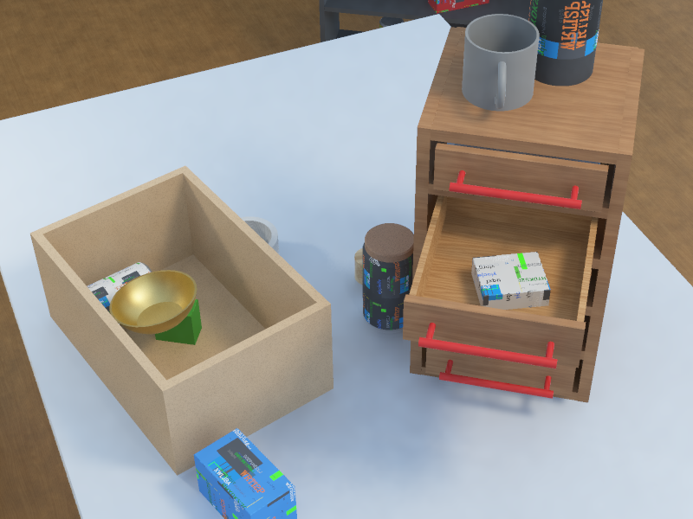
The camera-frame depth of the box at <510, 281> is 1.5 metres.
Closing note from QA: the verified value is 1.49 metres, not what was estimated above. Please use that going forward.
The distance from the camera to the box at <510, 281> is 1.49 metres.
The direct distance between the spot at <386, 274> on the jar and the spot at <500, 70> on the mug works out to 0.42 metres.
